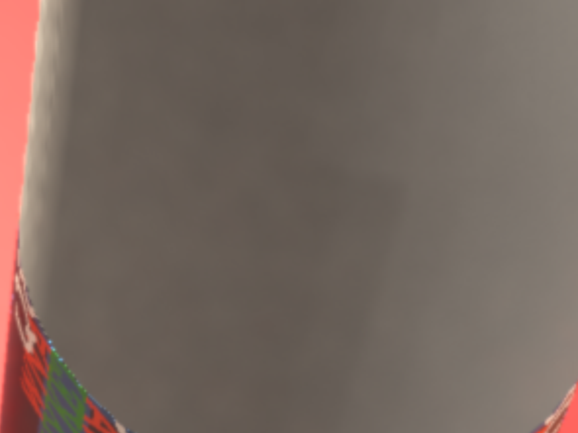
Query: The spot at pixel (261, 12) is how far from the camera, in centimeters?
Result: ~34.7 centimeters
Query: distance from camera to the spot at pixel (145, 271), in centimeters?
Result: ~38.6 centimeters
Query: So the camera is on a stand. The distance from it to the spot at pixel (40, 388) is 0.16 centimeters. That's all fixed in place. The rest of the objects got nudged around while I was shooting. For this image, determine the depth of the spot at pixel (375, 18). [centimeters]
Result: ~34.3 centimeters
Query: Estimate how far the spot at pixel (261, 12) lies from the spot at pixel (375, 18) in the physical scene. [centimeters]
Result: ~1.4 centimeters
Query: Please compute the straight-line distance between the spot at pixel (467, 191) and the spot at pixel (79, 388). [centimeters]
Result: ~8.8 centimeters
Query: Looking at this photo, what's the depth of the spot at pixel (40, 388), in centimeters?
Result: It looks closer to 43.7 centimeters, so I'd double-check that 0.16 centimeters.
